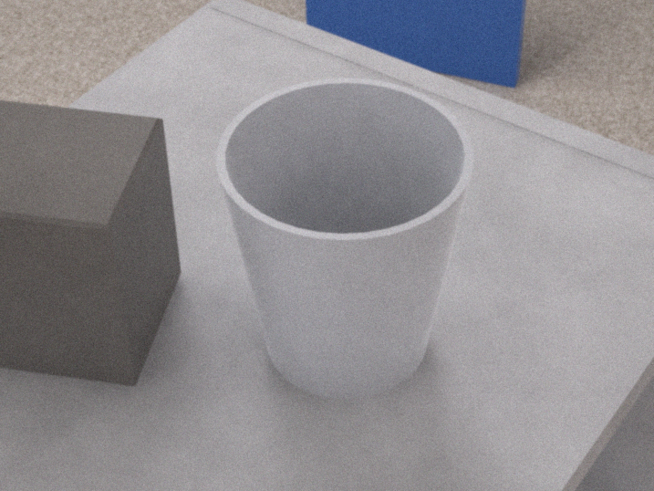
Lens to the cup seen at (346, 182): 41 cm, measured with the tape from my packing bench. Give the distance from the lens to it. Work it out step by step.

Depth ~ 41.0 cm (given)
Answer: 41.0 cm
